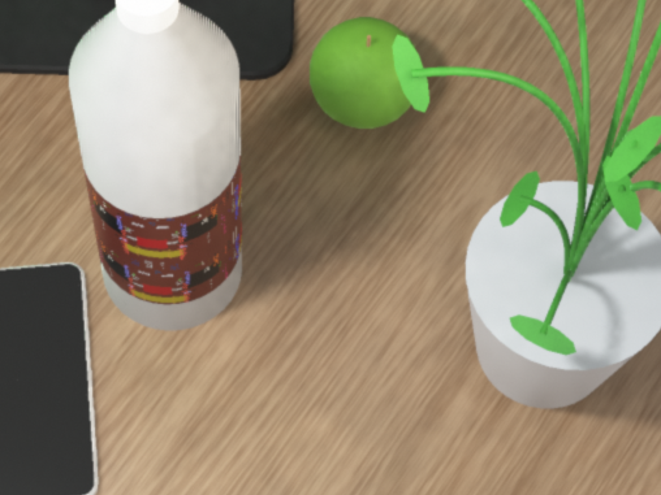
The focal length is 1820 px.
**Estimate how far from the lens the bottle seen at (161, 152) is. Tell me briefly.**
I'd say 92.3cm.

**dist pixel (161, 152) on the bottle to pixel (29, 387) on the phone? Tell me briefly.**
Straight line: 24.1cm.

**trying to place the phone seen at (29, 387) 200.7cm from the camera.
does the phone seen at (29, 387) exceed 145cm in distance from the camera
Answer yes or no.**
No

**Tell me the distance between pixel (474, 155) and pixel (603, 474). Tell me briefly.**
22.8cm

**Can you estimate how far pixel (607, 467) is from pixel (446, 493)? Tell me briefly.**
Around 9.9cm, point to point.

